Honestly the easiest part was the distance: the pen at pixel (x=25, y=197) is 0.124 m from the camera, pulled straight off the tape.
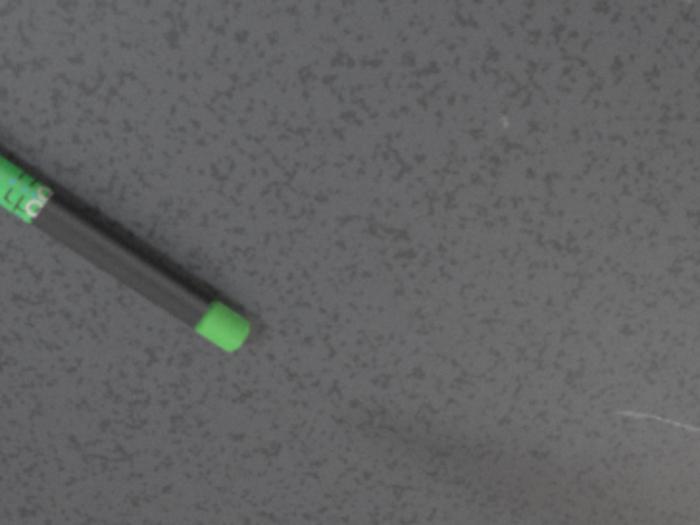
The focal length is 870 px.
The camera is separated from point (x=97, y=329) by 0.139 m.
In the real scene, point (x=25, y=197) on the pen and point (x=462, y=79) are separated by 0.062 m, point to point.
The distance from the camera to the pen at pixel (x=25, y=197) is 0.124 m.
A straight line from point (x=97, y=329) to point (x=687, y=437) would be 0.1 m long.
